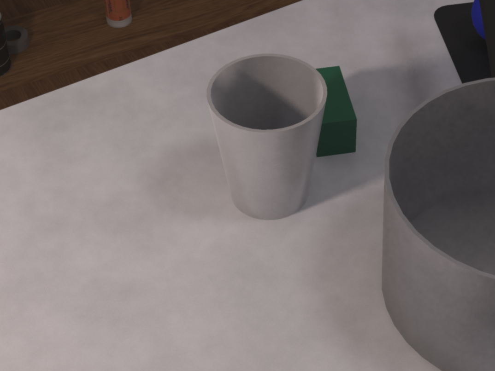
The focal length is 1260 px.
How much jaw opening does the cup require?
Just about 7.8cm.
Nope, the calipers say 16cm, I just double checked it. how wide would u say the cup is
The answer is 16cm.
